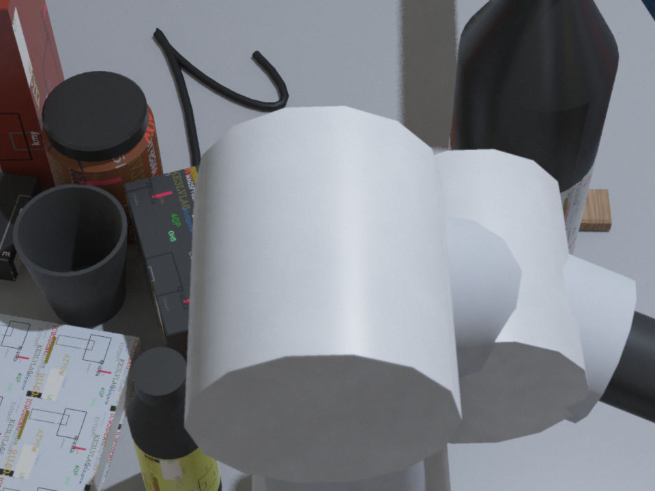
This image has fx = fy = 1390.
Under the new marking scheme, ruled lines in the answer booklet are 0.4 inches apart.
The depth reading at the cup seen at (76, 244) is 37.4 inches.
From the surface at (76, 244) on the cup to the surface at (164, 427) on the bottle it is 8.8 inches.
